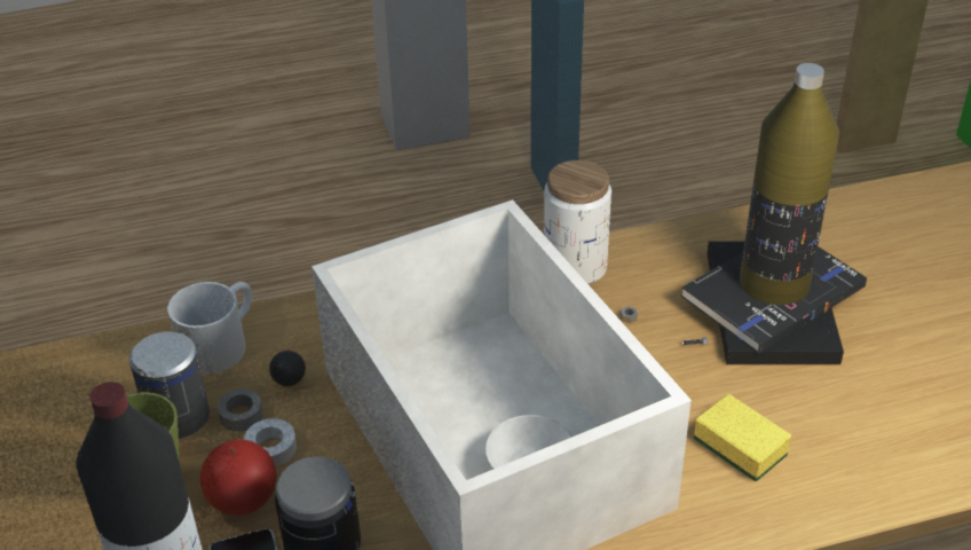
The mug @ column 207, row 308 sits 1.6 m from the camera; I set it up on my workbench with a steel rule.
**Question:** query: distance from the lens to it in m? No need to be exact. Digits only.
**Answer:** 1.6

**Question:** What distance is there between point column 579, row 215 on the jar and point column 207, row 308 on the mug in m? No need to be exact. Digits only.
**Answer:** 0.5

